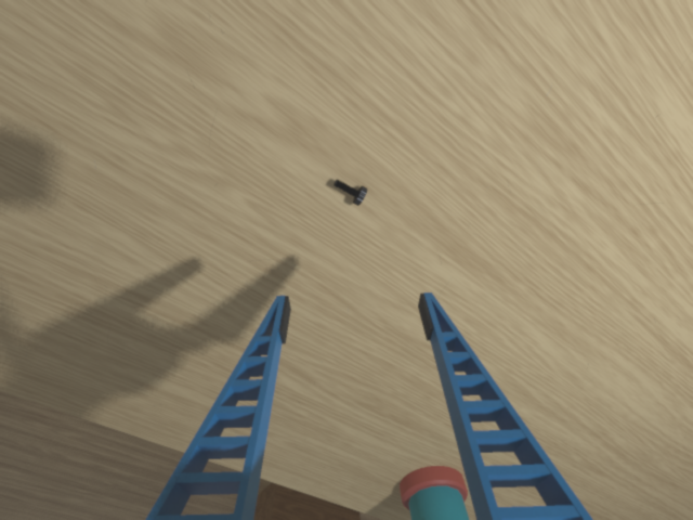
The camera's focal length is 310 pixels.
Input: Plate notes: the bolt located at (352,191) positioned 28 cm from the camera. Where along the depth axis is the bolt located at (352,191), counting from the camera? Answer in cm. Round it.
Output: 28 cm.
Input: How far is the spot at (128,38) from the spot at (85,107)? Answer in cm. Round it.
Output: 7 cm.
